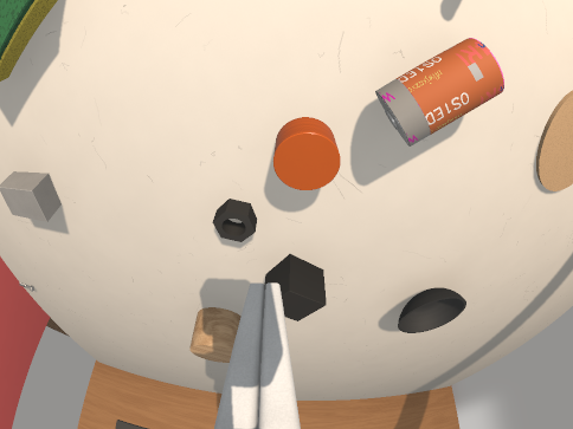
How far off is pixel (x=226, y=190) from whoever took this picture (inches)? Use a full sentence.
Pixel (x=226, y=190) sits 6.9 inches from the camera.

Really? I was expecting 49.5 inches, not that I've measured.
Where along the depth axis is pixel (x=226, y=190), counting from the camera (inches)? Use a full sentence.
The camera is separated from pixel (x=226, y=190) by 6.9 inches.

